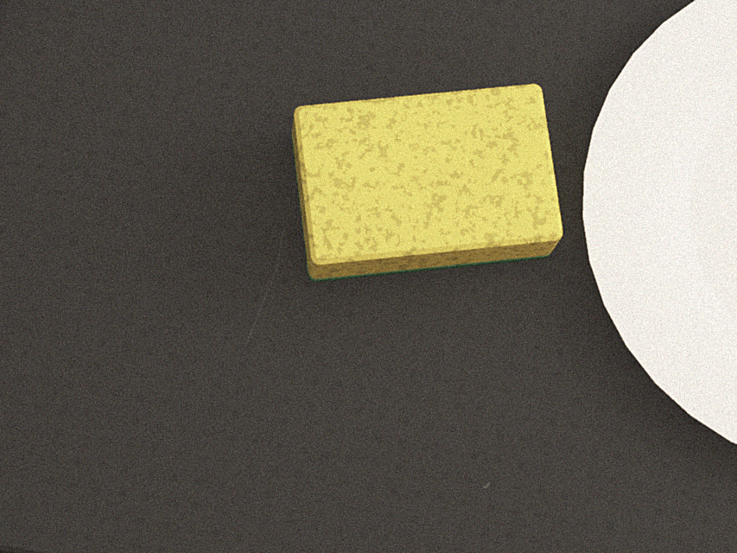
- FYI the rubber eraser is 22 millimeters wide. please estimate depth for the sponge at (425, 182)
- 876 millimeters
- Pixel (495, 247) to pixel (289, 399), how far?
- 113 millimeters
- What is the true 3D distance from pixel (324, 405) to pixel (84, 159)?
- 156 millimeters
